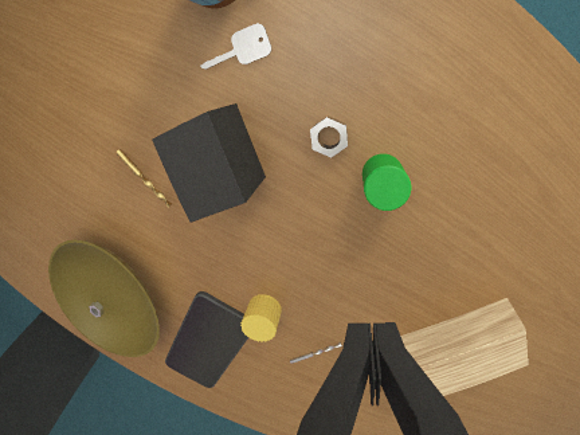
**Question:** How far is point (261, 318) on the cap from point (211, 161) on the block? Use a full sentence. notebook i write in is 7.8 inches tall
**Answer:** From point (261, 318) on the cap to point (211, 161) on the block it is 5.9 inches.

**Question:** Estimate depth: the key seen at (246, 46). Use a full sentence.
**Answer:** Relative to the camera, the key seen at (246, 46) sits at a depth of 9.1 inches.

